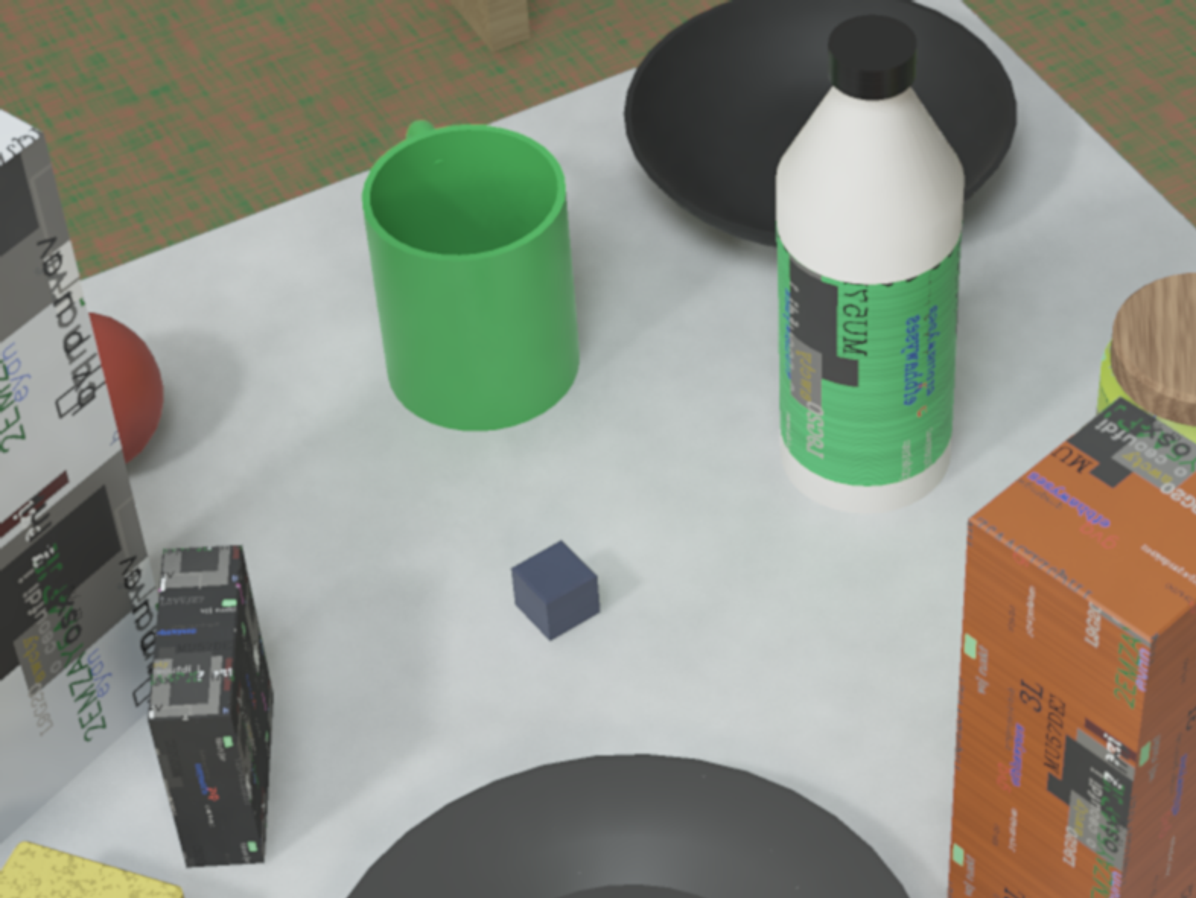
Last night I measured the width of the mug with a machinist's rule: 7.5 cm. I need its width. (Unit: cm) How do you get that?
Actual span = 7.5 cm, as given
Answer: 7.5 cm
